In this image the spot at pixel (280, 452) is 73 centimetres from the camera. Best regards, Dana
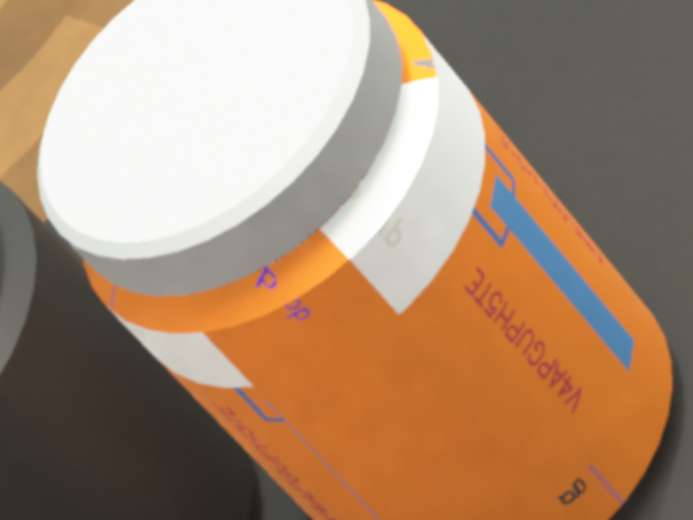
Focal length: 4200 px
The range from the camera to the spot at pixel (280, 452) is 73 centimetres.
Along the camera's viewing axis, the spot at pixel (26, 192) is 244.1 centimetres out.
